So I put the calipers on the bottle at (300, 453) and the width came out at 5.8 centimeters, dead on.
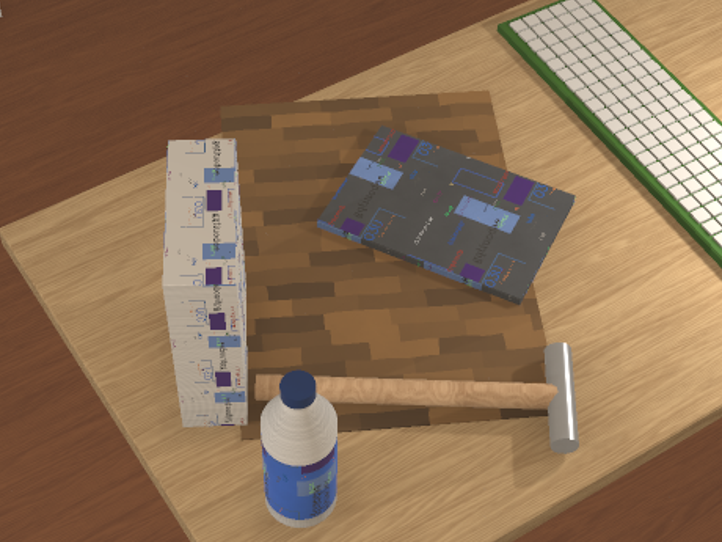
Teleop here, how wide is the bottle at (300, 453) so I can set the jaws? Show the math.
True size = 5.8 cm (your figure)
Answer: 5.8 cm
